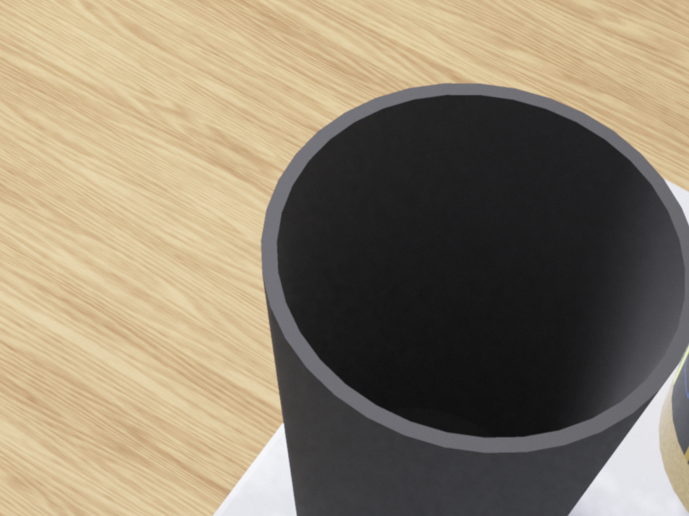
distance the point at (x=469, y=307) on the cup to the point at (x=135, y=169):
1016 millimeters
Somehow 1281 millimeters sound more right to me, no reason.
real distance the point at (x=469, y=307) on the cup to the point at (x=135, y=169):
1016 millimeters
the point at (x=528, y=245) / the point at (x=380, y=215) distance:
34 millimeters
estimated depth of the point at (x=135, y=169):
1409 millimeters
